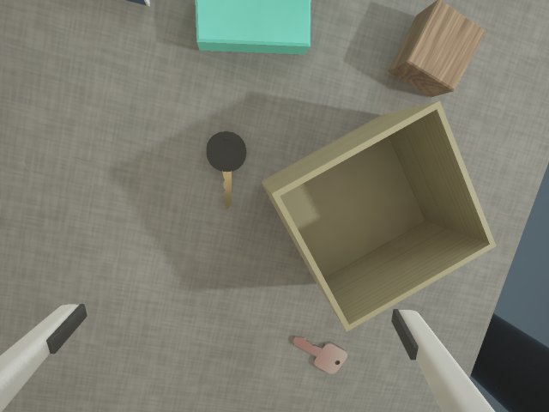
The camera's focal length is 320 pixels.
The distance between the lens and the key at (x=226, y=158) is 20.9 cm.
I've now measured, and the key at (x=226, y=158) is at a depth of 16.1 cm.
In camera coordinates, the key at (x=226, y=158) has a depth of 16.1 cm.
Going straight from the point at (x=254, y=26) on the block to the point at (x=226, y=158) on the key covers 6.1 cm.
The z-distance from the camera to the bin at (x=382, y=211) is 17.7 cm.
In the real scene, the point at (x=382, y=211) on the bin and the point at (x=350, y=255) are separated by 3 cm, point to point.
